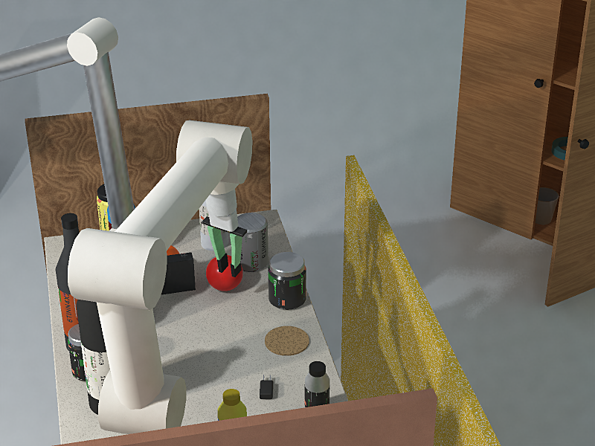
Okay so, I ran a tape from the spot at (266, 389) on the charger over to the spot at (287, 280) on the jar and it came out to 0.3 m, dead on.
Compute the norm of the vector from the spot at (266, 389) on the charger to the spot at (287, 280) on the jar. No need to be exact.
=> 0.3 m
